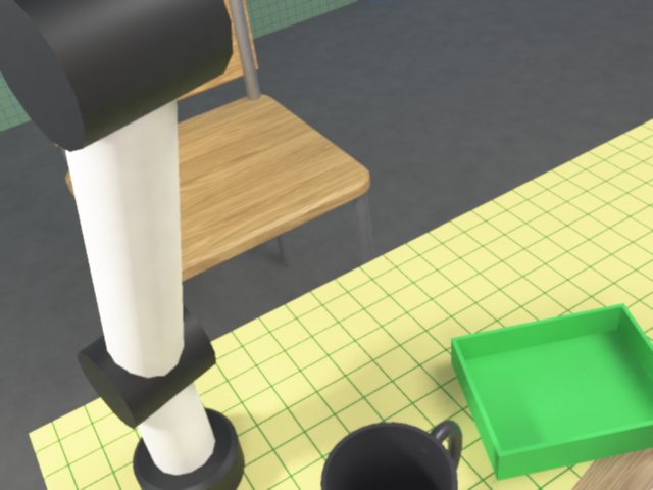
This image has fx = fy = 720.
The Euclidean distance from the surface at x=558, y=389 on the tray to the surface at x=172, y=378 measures 30.2cm.
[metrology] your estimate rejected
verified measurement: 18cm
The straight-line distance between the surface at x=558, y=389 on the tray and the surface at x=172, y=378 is 18cm.
